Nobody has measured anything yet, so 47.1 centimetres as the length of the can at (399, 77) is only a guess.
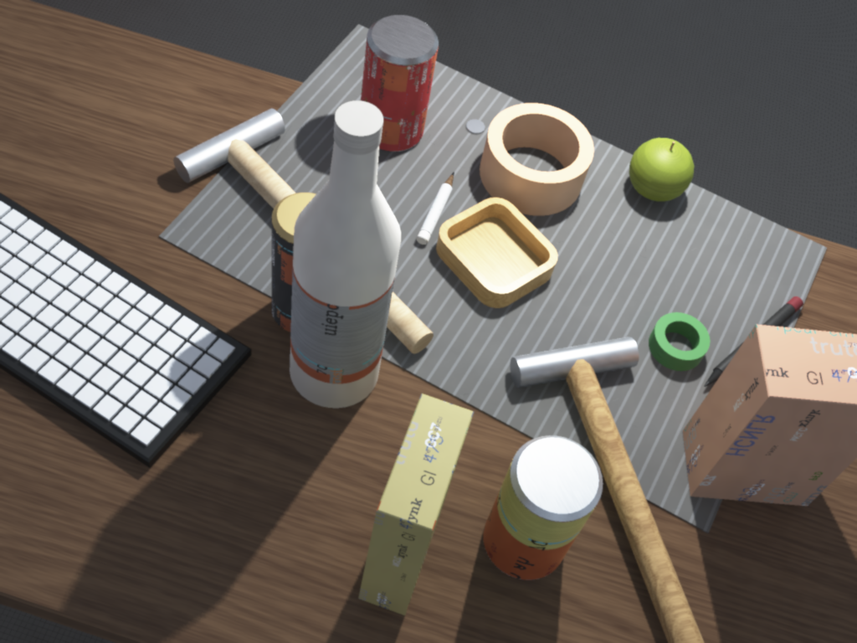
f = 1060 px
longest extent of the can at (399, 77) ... 13 centimetres
